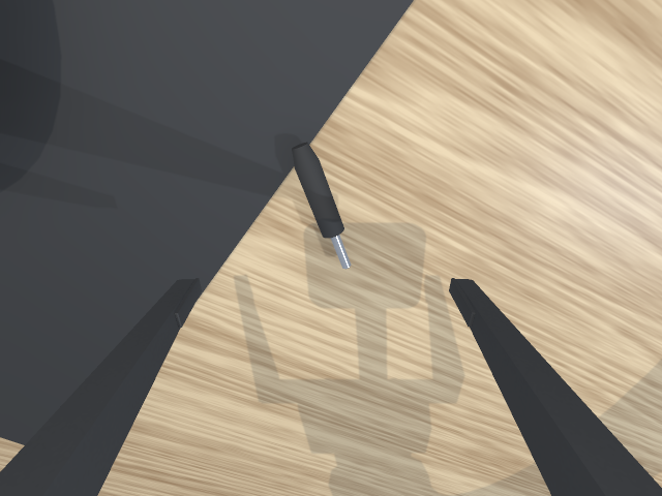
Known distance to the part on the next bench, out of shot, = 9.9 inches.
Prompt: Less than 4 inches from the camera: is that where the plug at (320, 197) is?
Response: no

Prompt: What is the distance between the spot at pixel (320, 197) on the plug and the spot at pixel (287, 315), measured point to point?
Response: 2.7 inches

